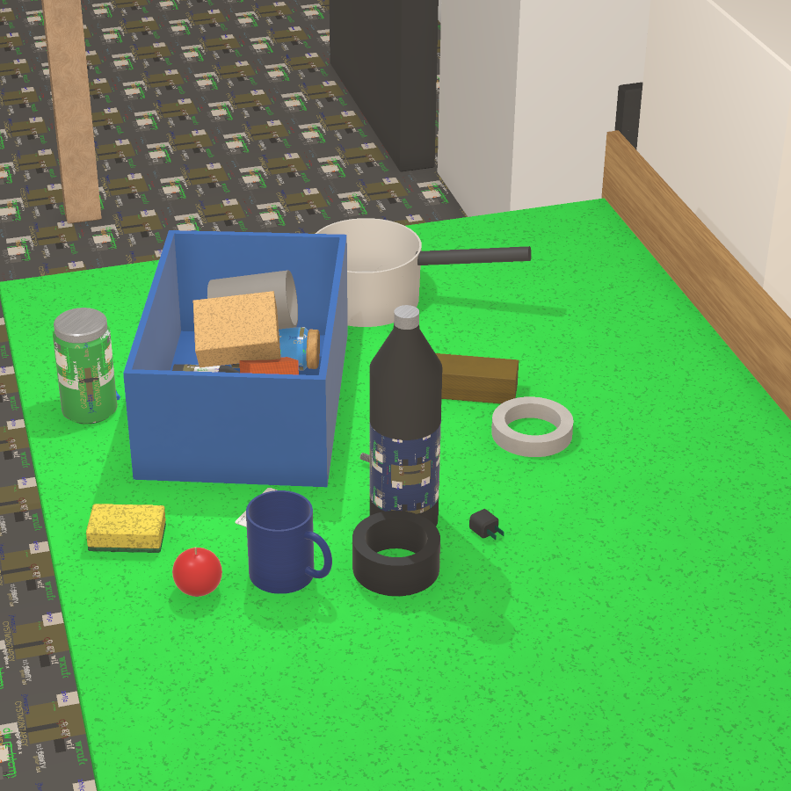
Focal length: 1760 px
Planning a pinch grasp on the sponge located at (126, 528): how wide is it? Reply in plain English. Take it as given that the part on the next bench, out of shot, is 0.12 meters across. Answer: The span of the sponge located at (126, 528) from edge to edge is 0.06 meters.
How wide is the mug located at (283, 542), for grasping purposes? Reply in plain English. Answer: In reality, the mug located at (283, 542) is 0.09 meters wide.
